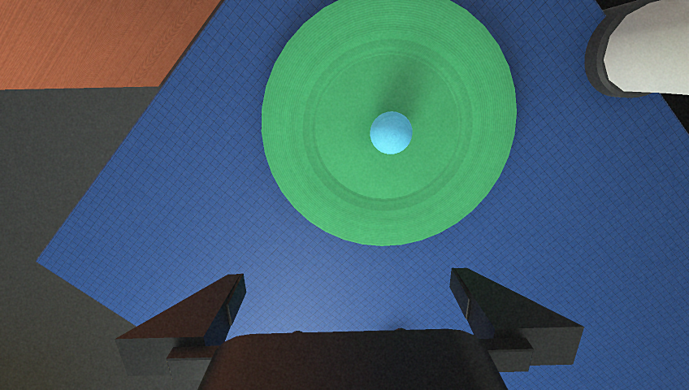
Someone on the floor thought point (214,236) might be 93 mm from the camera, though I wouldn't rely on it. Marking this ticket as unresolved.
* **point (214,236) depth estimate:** 397 mm.
